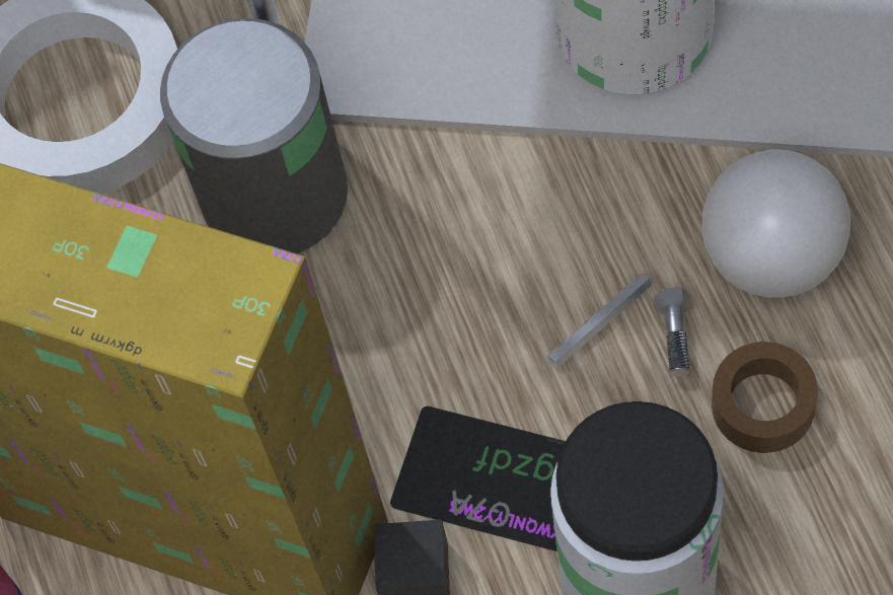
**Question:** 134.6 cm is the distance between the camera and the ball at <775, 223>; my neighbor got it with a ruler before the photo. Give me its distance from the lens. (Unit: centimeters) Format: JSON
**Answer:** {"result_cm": 134.6}

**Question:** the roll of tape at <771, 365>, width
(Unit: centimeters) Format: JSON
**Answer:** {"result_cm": 6.3}

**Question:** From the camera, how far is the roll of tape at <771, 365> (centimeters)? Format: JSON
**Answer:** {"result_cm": 138.8}

